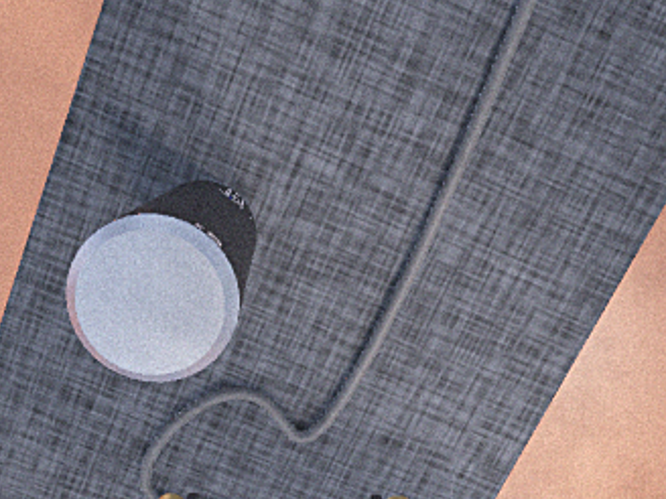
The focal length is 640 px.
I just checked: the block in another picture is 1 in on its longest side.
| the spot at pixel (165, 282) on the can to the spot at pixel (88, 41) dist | 7 in |
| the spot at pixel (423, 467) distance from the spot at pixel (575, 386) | 4 in |
